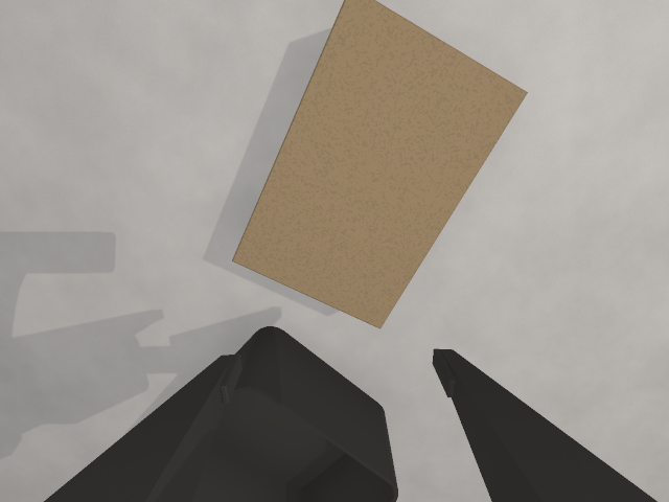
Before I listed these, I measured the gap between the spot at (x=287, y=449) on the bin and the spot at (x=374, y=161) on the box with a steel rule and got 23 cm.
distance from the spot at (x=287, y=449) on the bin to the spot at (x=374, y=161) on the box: 23 cm
